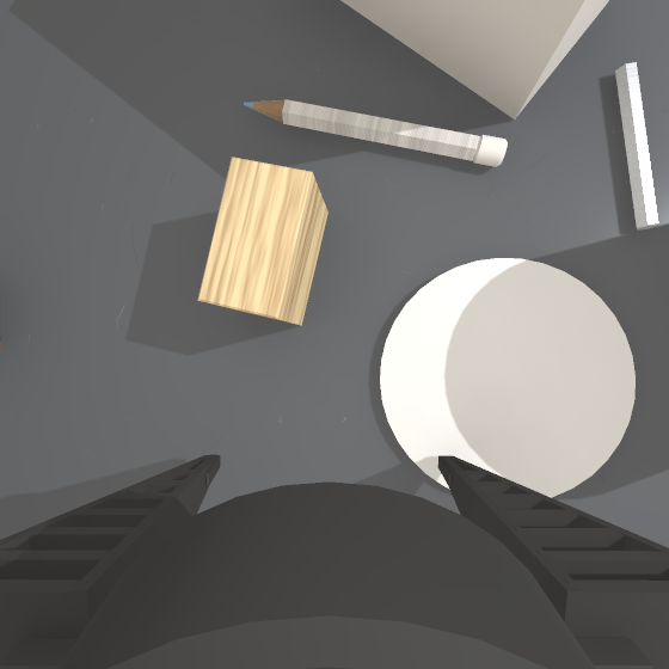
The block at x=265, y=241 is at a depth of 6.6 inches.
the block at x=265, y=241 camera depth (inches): 6.6
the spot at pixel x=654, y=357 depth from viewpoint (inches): 7.8
